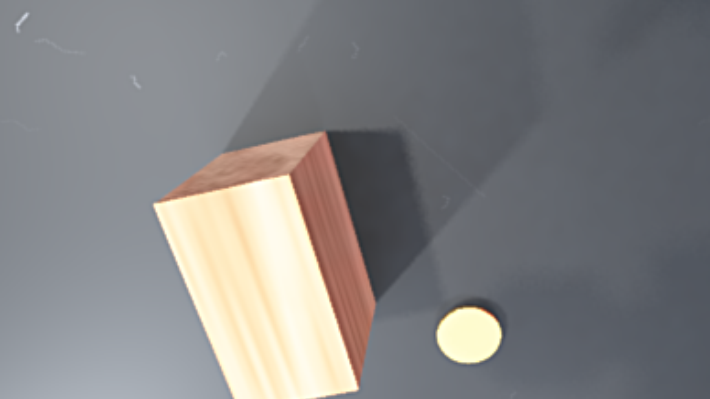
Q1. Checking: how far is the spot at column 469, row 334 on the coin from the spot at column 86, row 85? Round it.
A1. Estimated: 0.12 meters.

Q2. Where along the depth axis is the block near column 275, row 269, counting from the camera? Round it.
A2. It's about 0.12 meters away.

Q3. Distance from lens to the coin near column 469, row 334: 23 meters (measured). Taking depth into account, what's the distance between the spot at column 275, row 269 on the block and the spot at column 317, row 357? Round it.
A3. ~0.02 meters

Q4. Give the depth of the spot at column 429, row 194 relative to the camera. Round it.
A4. Estimated at 0.16 meters.

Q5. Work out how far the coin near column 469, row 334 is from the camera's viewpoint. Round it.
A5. Roughly 0.17 meters. The 23 meters figure must have the wrong number or unit.

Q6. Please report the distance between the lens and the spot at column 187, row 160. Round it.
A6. 0.16 meters.

